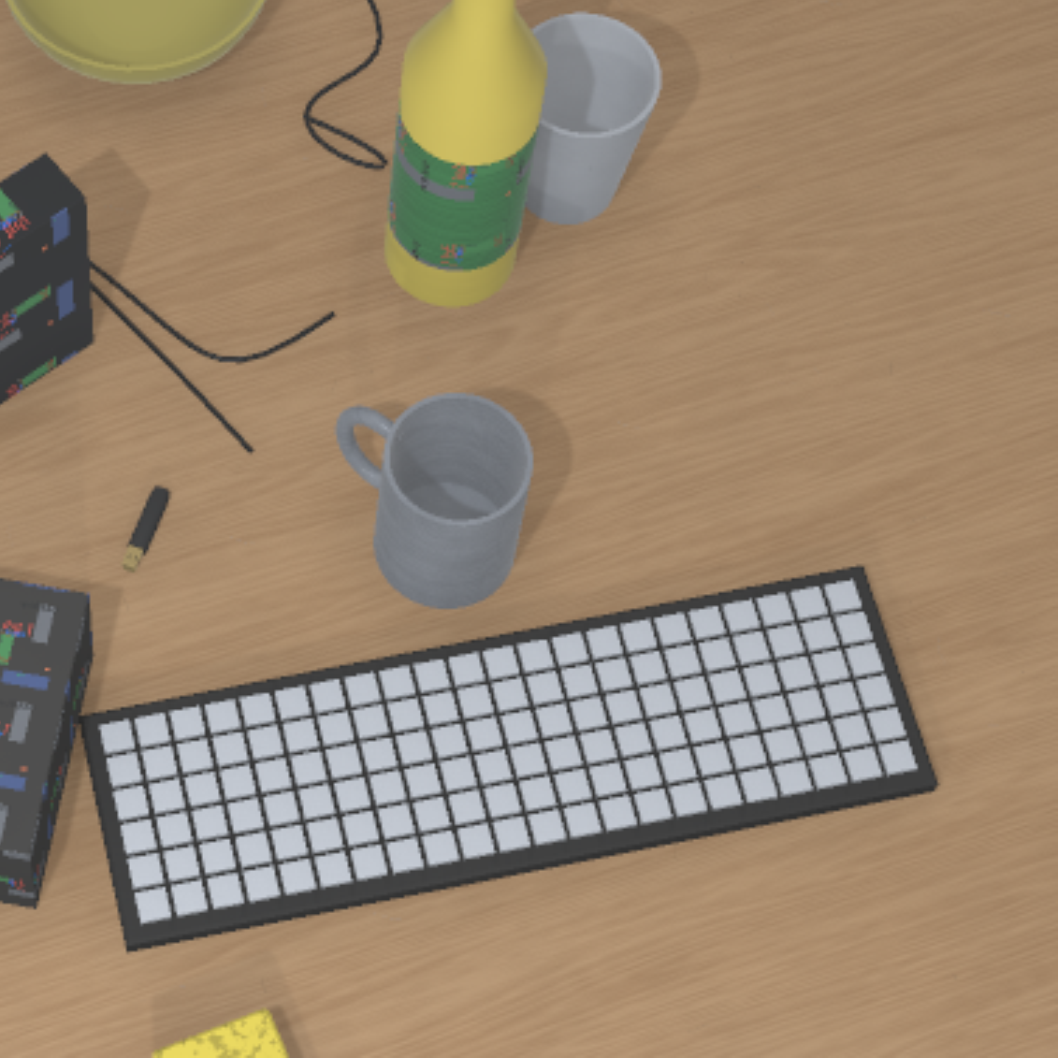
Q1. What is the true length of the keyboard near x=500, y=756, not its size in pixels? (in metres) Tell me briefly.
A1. Maybe 0.43 m.

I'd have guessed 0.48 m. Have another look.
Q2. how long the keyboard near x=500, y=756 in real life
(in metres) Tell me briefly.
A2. Around 0.43 m long.

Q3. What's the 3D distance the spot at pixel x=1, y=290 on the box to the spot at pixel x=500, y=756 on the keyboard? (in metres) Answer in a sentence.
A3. I get 0.36 m.

